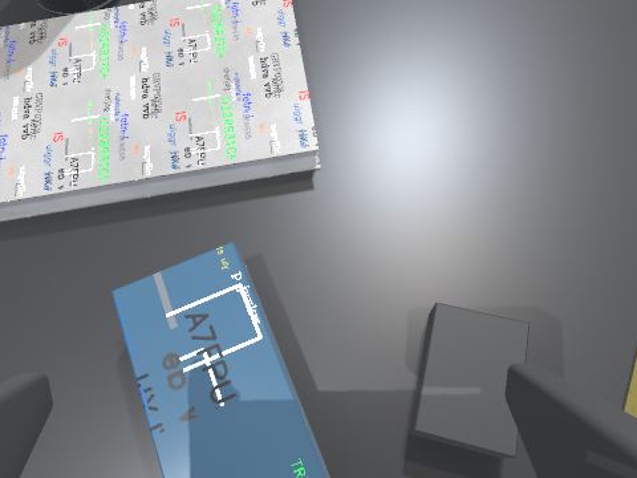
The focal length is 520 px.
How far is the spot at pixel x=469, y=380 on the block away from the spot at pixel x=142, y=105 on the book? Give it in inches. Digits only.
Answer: 8.1
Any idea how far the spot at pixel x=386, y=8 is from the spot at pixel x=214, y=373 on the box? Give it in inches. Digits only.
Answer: 9.2
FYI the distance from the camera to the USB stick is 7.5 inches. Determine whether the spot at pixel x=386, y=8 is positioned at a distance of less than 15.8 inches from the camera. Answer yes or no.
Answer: Yes
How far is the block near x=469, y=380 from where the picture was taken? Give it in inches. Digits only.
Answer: 8.2
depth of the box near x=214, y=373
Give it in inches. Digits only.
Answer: 7.9
